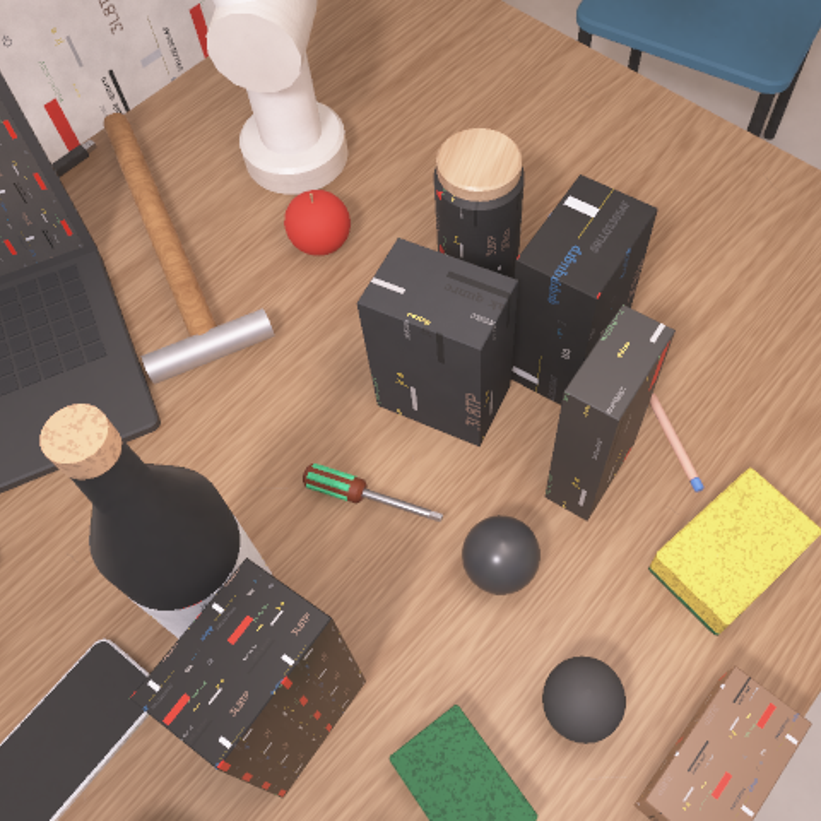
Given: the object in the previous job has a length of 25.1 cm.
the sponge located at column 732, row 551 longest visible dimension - 11.3 cm.
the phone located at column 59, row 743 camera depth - 59.7 cm.
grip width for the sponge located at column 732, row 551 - 6.9 cm.
